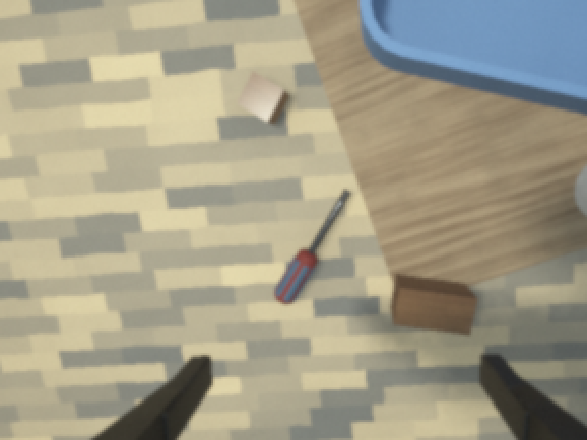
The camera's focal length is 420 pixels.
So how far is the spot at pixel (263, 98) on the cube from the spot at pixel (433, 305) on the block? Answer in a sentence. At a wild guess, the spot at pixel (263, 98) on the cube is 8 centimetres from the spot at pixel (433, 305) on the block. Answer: It's about 20.2 centimetres.
